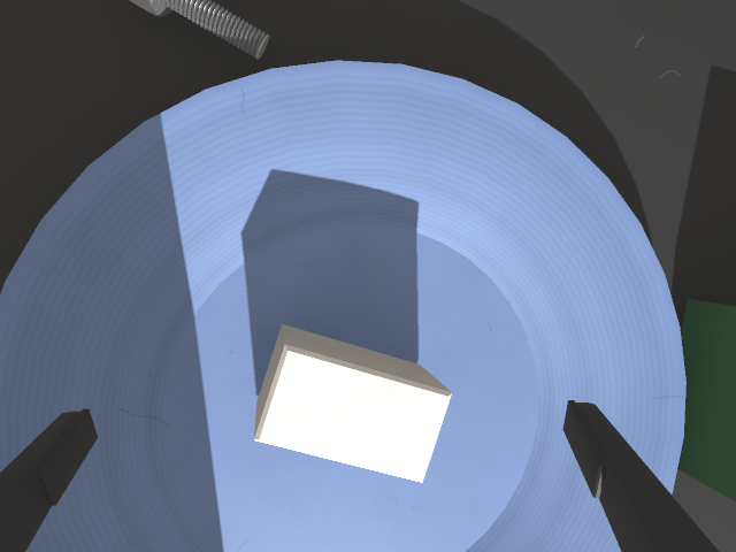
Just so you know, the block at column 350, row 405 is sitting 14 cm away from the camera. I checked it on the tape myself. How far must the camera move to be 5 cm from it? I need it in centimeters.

9 cm

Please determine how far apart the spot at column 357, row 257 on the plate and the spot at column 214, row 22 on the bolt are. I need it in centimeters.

around 7.8 cm

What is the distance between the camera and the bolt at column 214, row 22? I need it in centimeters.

around 15.4 cm

